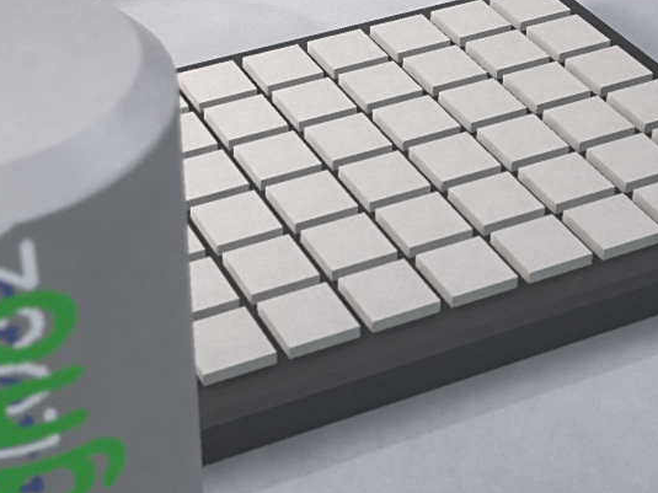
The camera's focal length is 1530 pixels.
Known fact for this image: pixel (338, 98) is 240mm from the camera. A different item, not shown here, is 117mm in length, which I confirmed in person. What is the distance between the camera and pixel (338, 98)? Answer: 240mm
